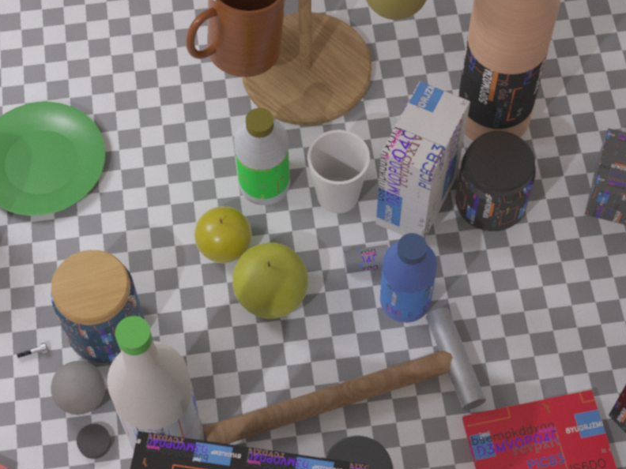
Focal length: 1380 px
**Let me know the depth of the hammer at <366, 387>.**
4.8 ft or so.

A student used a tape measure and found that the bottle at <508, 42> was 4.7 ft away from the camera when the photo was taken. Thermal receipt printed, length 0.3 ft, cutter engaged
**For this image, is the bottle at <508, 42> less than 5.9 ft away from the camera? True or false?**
true

